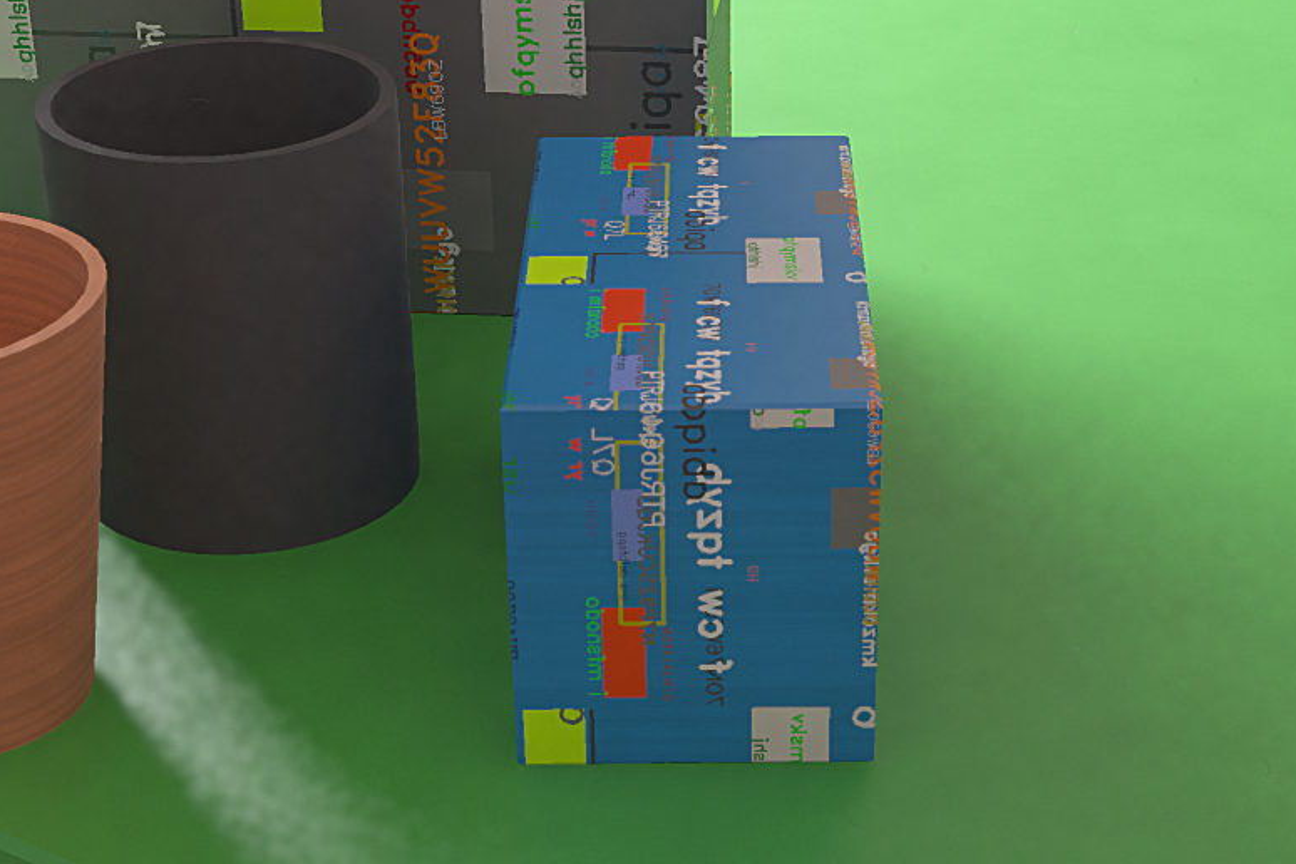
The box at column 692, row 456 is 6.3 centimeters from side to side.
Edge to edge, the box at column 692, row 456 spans 6.3 centimeters.
